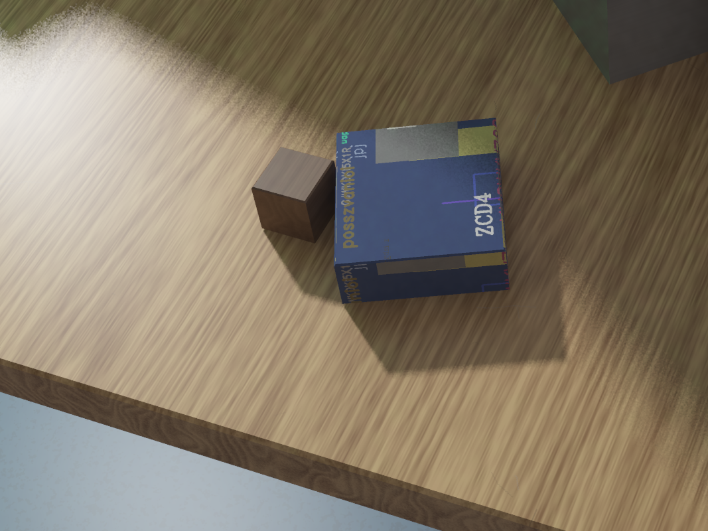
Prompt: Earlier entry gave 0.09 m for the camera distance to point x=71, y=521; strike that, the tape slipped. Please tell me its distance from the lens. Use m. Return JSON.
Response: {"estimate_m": 1.671}

